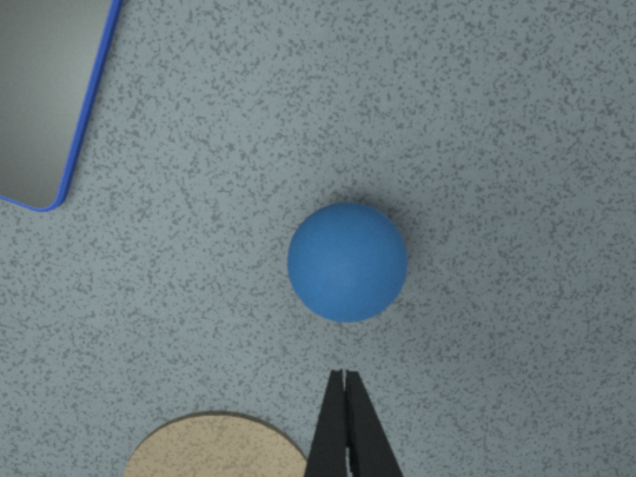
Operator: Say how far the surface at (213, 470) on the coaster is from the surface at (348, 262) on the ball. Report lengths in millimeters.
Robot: 144
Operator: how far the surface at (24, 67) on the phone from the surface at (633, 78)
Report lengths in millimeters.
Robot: 240
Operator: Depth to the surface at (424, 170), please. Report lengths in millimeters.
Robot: 233
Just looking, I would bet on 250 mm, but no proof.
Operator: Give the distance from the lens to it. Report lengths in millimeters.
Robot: 233
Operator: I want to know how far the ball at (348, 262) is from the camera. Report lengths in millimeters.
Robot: 195
